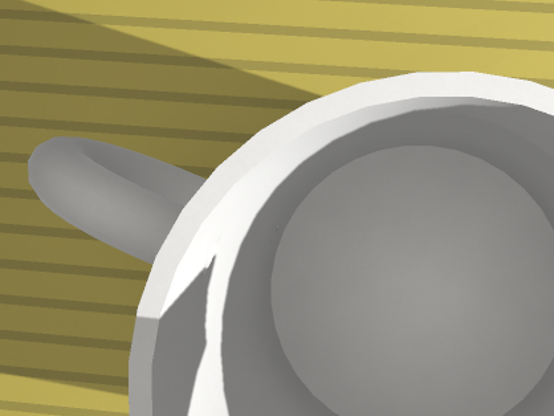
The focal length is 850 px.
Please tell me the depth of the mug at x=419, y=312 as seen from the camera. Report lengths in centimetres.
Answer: Approx. 20.8 centimetres
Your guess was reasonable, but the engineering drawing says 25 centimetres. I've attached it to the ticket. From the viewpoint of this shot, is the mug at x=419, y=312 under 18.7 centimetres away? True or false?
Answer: False
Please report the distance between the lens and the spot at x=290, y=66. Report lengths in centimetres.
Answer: Approx. 25.9 centimetres
